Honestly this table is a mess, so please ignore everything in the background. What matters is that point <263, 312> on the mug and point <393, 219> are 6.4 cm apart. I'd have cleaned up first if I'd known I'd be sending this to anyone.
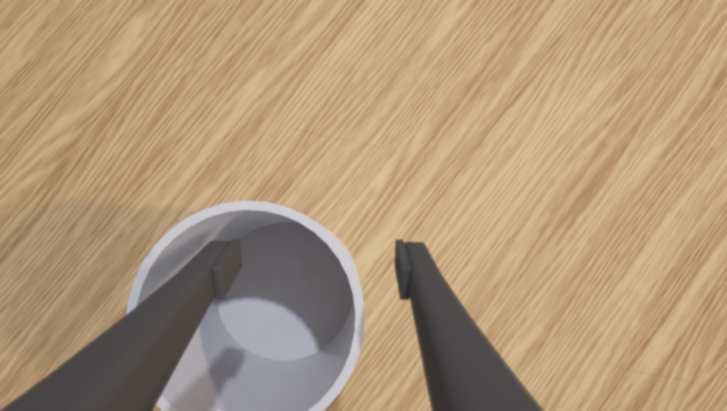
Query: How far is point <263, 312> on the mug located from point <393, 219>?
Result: 6.4 cm
